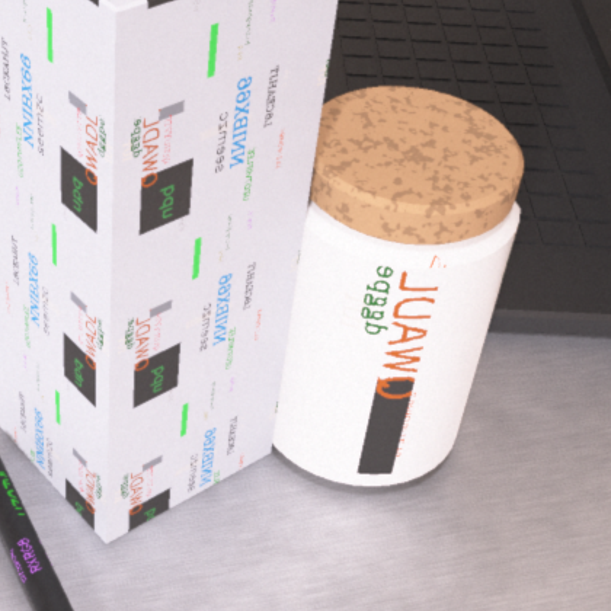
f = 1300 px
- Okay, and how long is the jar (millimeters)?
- Approx. 138 mm.
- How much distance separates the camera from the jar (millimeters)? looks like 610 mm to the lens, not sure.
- Approx. 401 mm.
